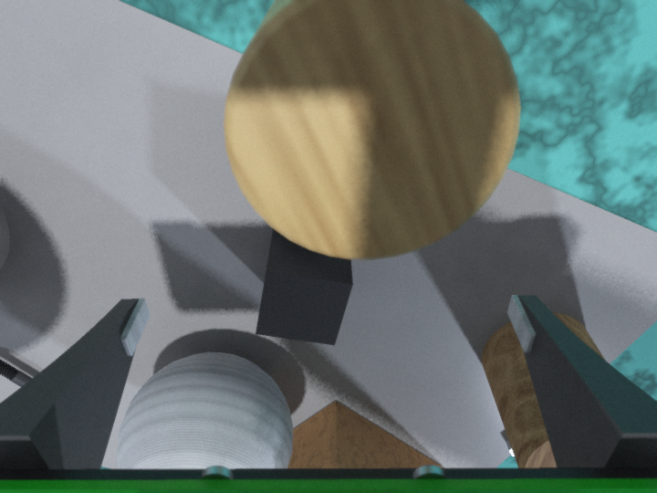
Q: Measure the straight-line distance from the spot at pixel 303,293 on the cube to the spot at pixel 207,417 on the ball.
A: 50 millimeters
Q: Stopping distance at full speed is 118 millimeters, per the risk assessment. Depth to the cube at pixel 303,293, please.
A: 146 millimeters
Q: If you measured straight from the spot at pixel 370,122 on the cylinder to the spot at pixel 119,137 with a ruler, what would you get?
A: 117 millimeters
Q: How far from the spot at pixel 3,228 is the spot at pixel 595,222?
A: 196 millimeters
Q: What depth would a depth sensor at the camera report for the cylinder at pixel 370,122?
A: 51 millimeters
